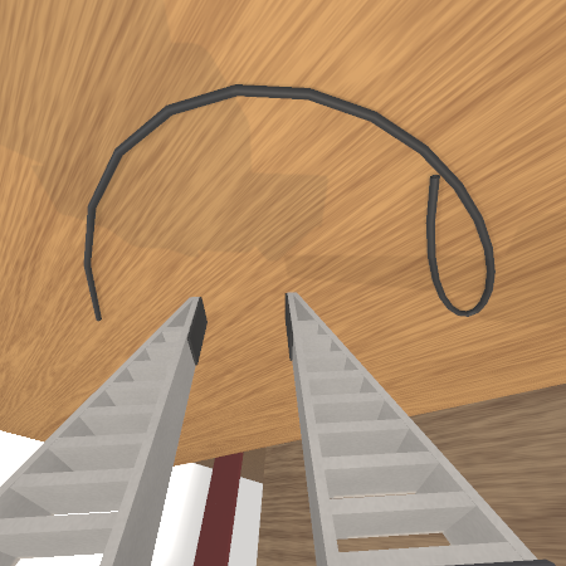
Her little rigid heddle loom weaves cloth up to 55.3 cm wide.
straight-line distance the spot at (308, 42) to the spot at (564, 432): 58 cm.
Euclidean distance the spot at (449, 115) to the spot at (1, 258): 22.6 cm.
